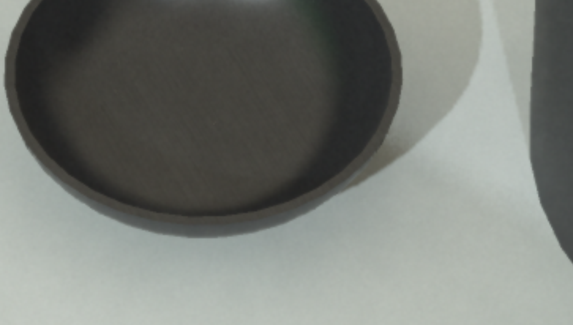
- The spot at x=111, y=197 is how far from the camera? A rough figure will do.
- 117 cm
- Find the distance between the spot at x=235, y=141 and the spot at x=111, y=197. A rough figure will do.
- 4 cm
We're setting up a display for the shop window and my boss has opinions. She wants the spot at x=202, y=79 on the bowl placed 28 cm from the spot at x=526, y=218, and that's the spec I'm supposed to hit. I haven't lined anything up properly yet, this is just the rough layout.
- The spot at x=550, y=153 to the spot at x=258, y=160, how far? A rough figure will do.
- 9 cm
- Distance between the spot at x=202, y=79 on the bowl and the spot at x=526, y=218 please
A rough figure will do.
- 10 cm
